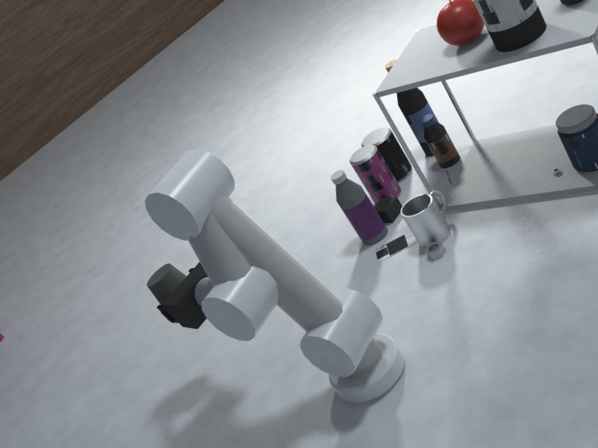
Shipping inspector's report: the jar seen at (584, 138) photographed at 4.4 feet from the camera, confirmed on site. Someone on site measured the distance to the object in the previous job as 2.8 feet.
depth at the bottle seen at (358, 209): 5.1 feet.
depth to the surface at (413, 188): 5.5 feet.
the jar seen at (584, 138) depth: 4.4 feet.
